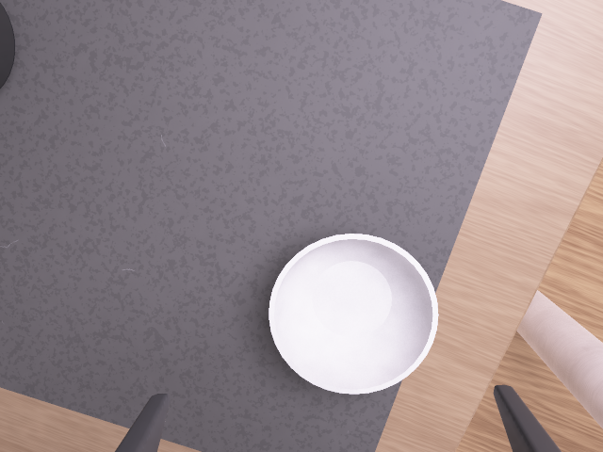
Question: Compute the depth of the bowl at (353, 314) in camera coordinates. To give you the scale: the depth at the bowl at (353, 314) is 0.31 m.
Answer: 0.31 m

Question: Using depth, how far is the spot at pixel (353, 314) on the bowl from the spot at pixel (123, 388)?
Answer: 0.16 m

